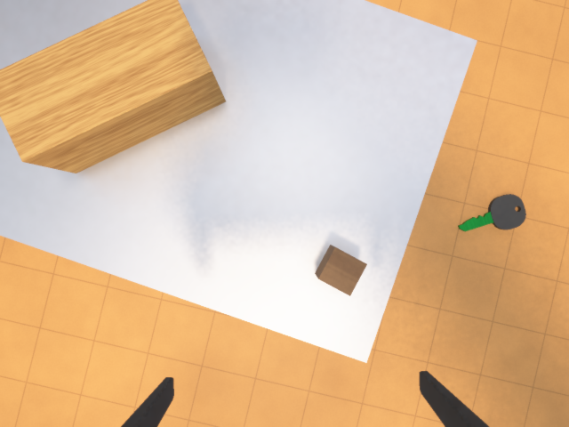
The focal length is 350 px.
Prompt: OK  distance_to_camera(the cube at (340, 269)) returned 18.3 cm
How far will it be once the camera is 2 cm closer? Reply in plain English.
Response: It works out to 16.3 cm.

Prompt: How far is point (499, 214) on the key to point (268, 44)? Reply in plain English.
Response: 16.4 cm

